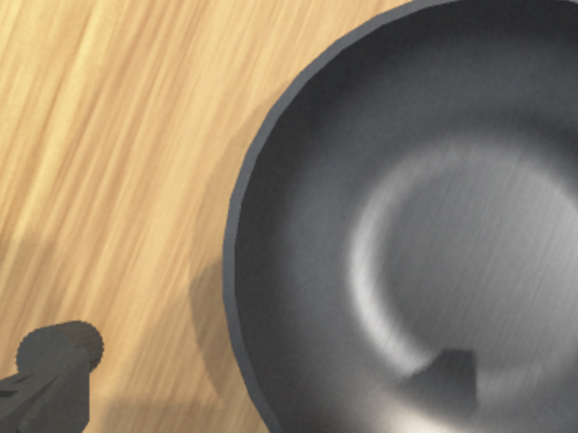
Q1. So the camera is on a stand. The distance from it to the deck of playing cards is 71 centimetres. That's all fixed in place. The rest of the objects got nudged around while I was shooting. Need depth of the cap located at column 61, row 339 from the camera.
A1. 19.6 centimetres

